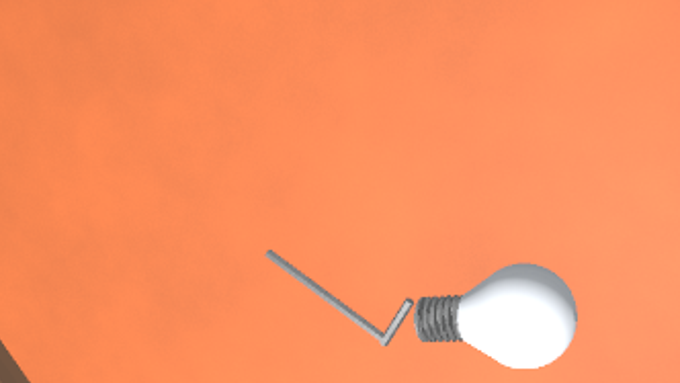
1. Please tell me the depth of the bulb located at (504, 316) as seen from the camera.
208mm
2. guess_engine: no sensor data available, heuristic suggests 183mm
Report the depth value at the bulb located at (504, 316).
208mm
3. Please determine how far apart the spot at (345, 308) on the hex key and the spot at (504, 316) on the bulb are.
69mm
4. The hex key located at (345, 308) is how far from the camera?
263mm
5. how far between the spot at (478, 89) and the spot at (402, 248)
57mm
